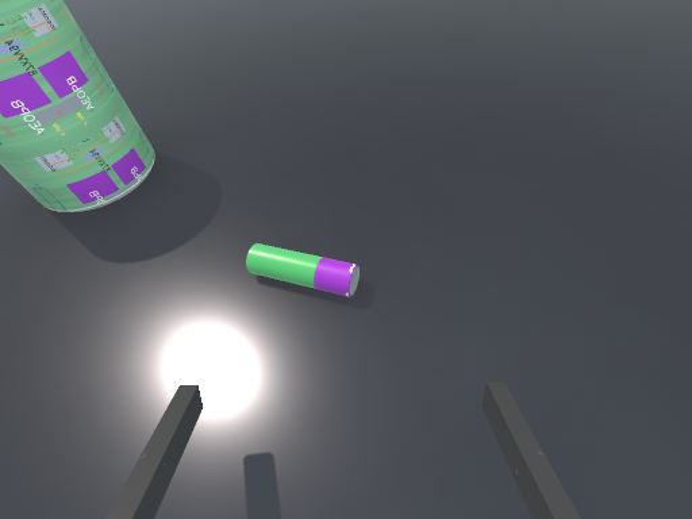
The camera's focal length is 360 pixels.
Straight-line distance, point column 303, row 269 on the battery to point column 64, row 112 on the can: 0.146 metres.
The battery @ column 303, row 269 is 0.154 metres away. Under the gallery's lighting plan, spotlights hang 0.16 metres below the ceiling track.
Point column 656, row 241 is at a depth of 0.159 metres.
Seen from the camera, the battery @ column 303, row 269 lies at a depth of 0.154 metres.
